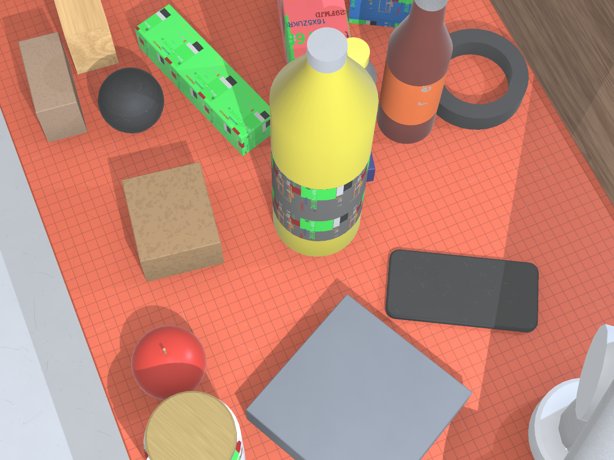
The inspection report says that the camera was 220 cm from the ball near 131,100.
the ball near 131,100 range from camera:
220 cm
